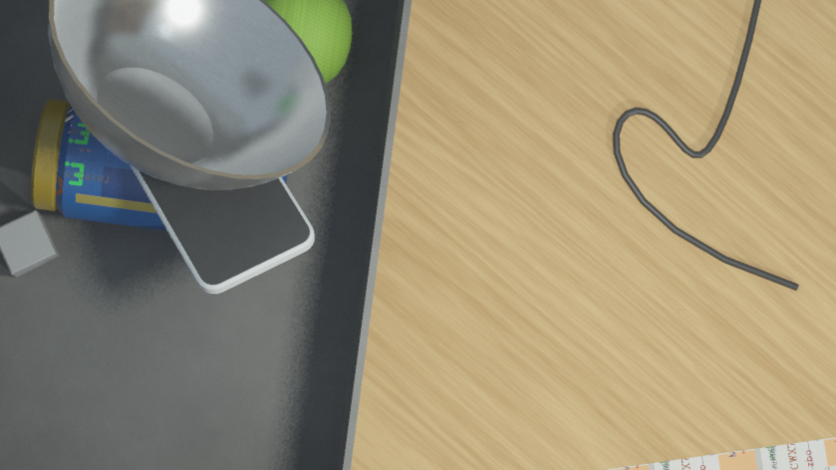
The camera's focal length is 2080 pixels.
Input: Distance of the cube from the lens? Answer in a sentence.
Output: Measured from the camera, the cube is 128 centimeters away.
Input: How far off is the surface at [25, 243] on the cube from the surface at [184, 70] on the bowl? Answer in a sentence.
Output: Measured point to point, the surface at [184, 70] on the bowl and the surface at [25, 243] on the cube are 15 centimeters apart.
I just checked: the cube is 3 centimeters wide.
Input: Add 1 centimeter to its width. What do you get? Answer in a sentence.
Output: That comes to 4 centimeters.
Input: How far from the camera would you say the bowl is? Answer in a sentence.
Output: The range from the camera to the bowl is 121 centimeters.
